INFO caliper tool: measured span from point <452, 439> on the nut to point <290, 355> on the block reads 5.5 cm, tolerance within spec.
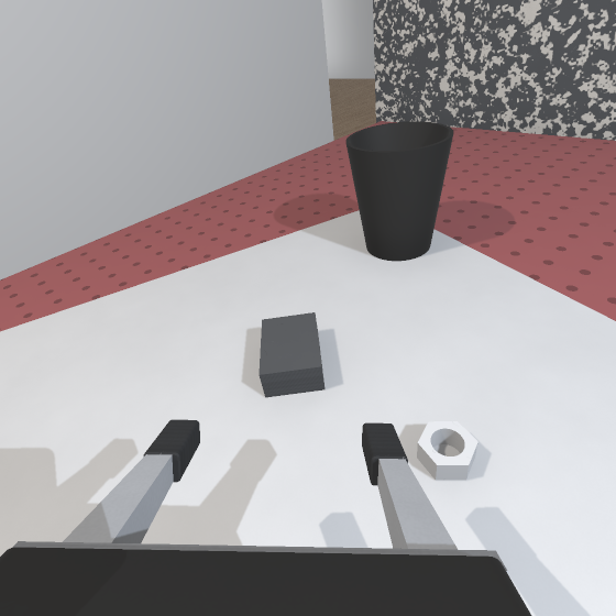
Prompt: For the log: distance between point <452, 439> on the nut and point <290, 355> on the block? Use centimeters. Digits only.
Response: 5.5

